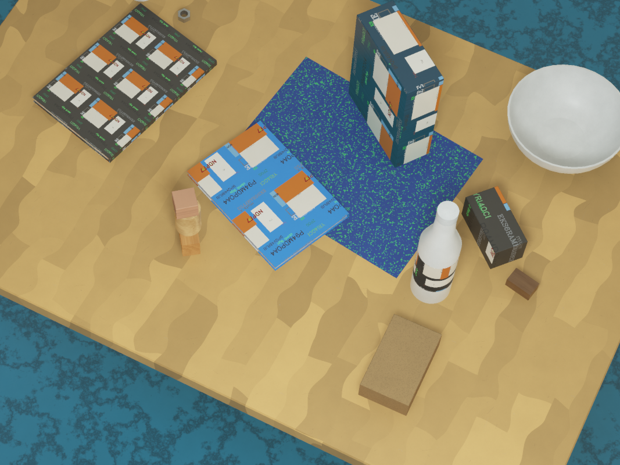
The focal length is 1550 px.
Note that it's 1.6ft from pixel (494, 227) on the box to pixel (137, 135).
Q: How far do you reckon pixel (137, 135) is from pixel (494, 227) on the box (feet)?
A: 1.6ft
